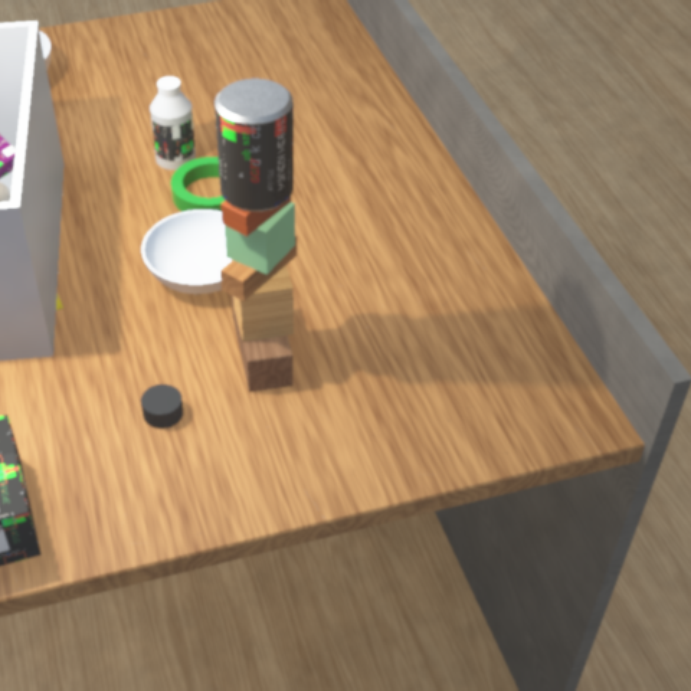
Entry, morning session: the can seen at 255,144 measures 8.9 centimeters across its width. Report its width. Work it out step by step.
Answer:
True span = 8.9 cm, as given
So the width is 8.9 cm.
